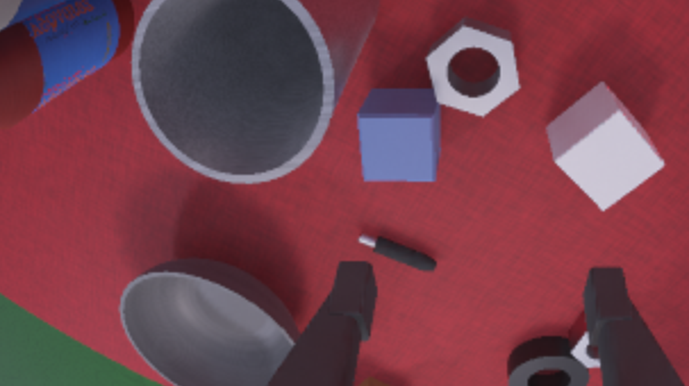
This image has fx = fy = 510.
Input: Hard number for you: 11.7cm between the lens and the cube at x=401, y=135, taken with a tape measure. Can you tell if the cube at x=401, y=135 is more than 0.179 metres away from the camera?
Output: no
